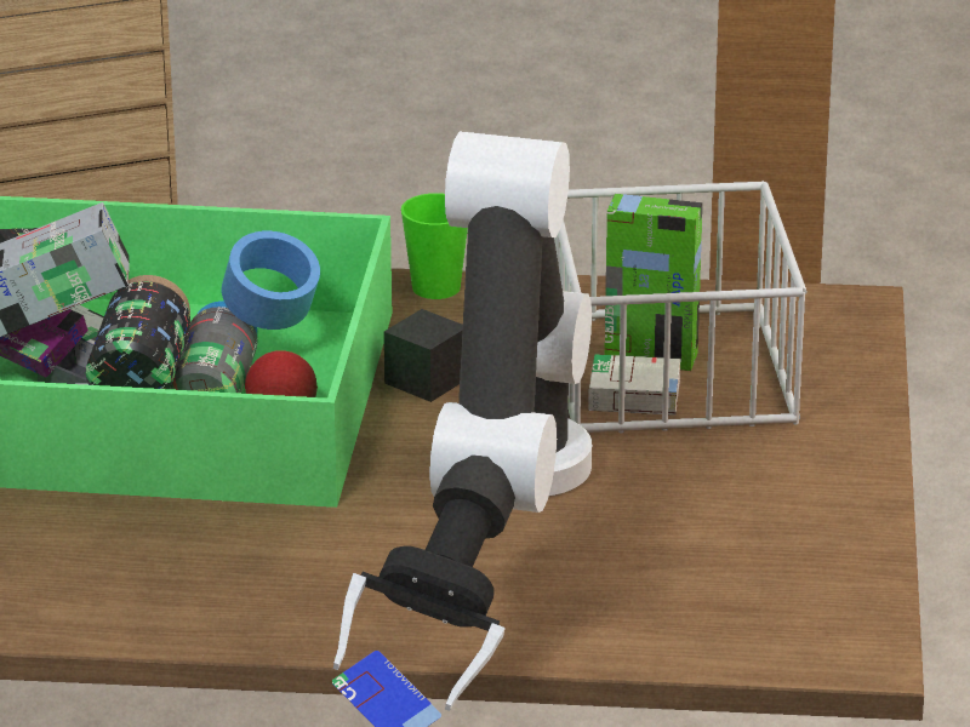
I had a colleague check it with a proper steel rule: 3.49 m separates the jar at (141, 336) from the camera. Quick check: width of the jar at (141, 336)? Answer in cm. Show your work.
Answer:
Distance from the camera = 349.0 cm, as given
Opposite edges: (102, 323), (182, 349)
Apparent span = √((182 − 102)² + (349 − 323)²) = 84 px
Focal length ≈ 3460 px
True span = distance from the camera × apparent span / focal length = 349.0 × 84 / 3460 = 8.5 cm
